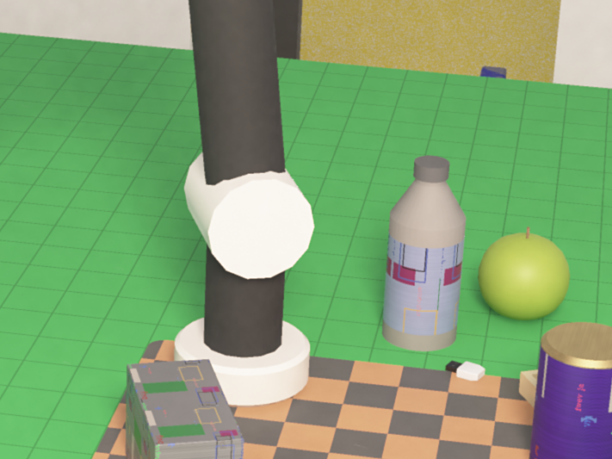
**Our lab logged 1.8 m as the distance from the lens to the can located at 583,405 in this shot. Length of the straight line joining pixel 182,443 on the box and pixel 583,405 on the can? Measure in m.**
0.3 m.

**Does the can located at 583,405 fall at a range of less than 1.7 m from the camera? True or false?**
False.

